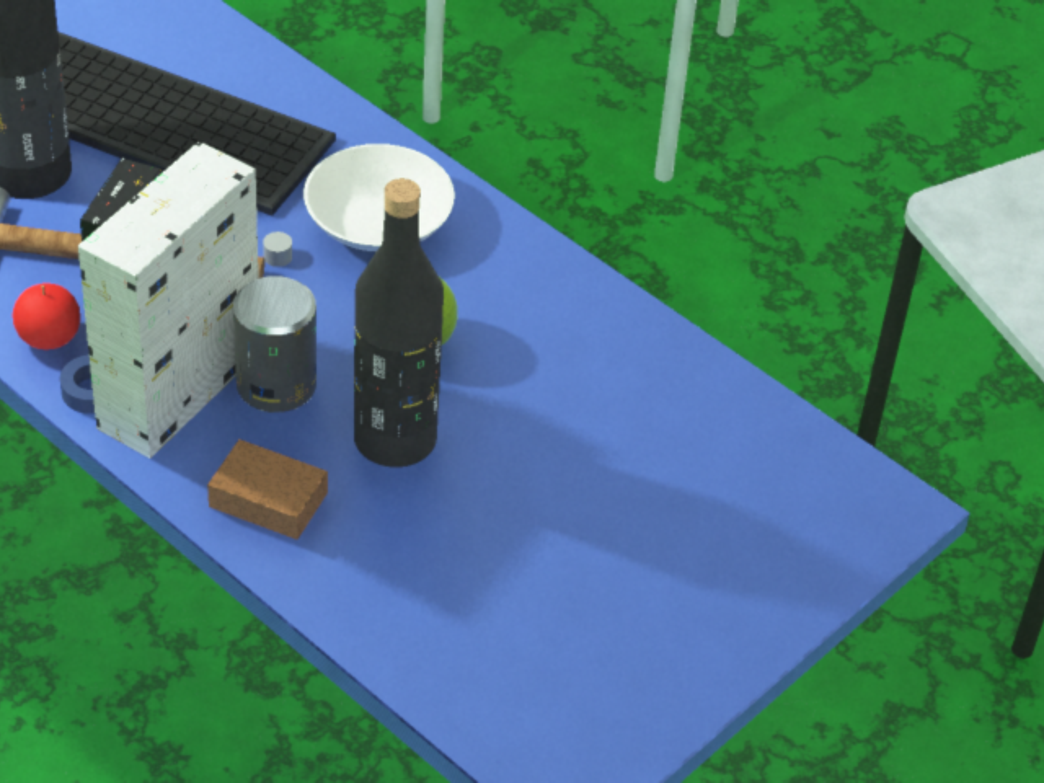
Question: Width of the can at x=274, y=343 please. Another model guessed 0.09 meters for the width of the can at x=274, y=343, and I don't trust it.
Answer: Around 0.07 meters.

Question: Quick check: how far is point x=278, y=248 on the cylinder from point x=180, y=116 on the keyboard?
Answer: Around 0.22 meters.

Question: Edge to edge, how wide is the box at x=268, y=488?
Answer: Around 0.06 meters.

